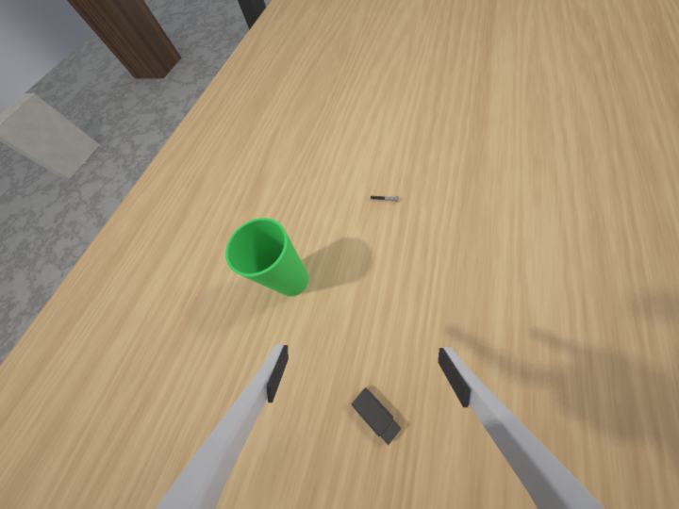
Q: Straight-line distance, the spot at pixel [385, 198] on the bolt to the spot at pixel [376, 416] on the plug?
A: 0.285 m.
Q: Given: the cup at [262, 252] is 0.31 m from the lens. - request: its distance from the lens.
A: 0.31 m.
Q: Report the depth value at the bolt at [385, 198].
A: 0.379 m.
